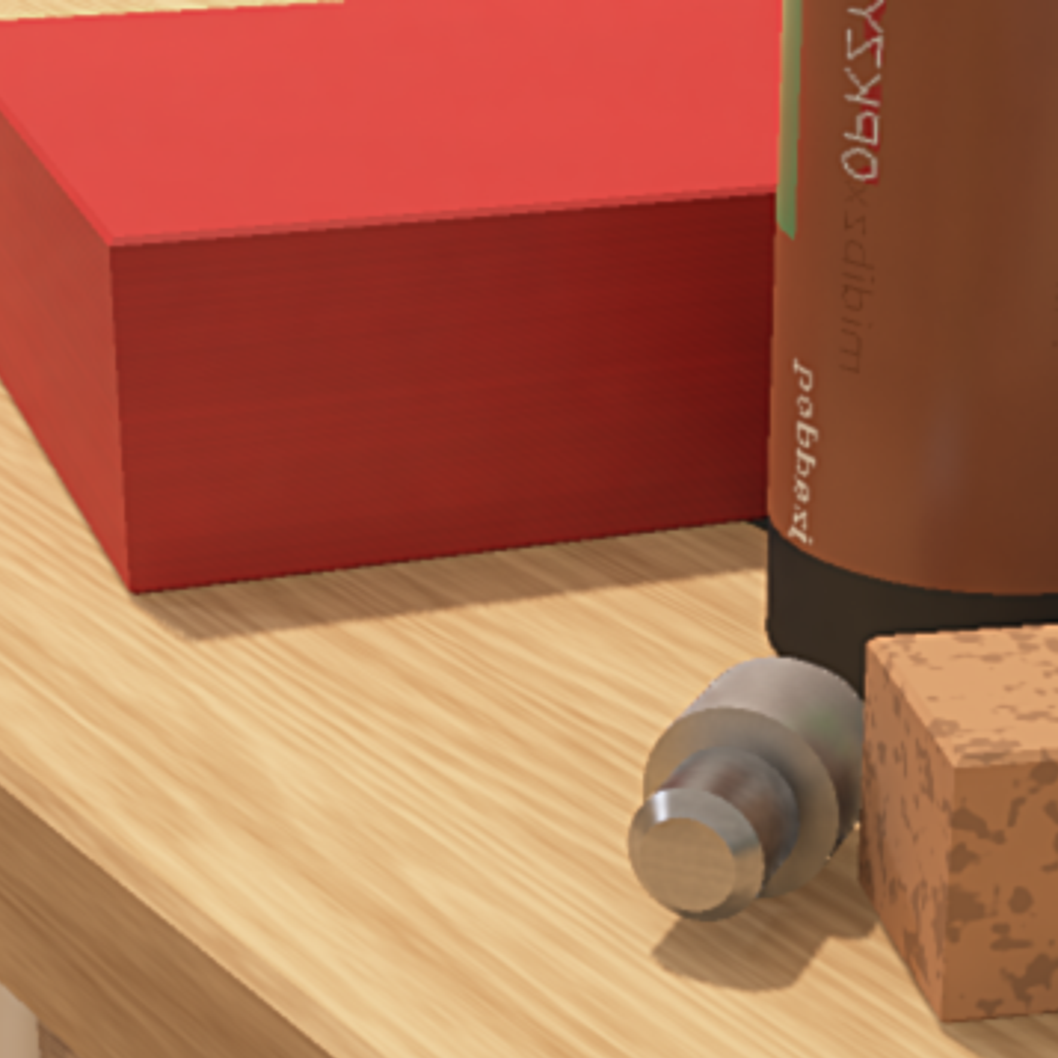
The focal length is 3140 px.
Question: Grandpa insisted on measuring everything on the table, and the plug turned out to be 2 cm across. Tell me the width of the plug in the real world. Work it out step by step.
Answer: True size ≈ 2.0 cm, as given
So the width is 2.0 cm.
